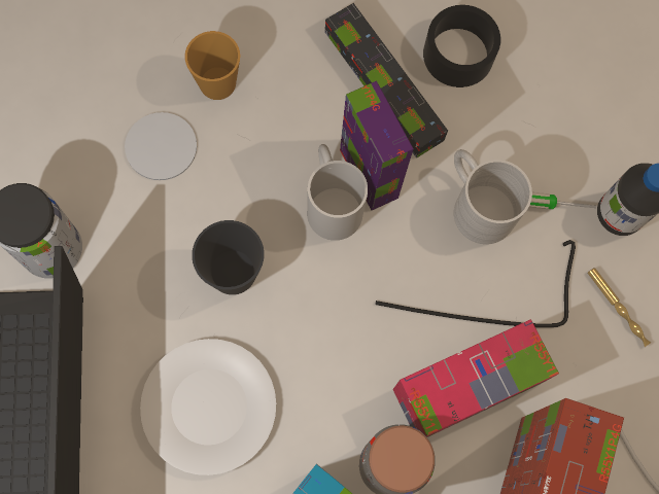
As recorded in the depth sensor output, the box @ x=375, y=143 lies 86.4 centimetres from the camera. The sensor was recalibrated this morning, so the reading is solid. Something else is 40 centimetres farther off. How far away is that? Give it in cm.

It works out to 126.4 centimetres.

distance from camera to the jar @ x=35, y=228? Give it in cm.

The camera is 85.6 centimetres from the jar @ x=35, y=228.

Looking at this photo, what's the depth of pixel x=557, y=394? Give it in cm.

95.1 centimetres.

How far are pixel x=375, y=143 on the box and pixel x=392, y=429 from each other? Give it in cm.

I get 25 centimetres.

